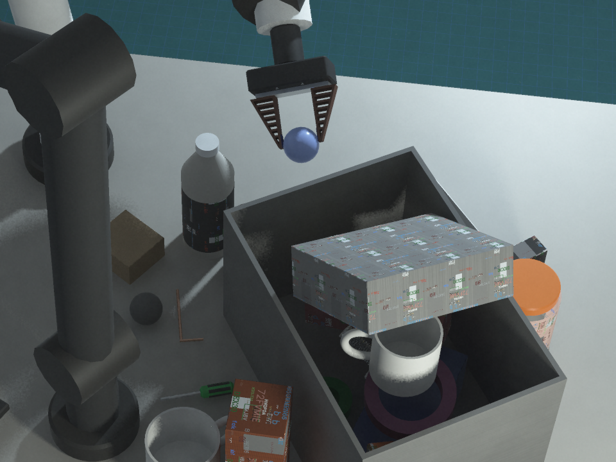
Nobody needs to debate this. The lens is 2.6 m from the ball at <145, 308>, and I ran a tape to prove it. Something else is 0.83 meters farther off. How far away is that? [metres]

3.43 meters

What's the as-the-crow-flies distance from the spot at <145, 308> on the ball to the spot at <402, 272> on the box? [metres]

0.5 meters

